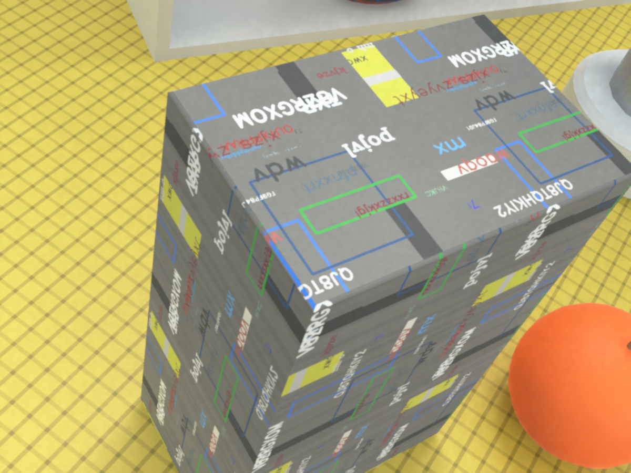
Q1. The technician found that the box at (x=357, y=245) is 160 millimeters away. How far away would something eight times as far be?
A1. 1280 millimeters.

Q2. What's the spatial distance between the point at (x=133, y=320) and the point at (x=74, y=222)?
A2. 53 millimeters.

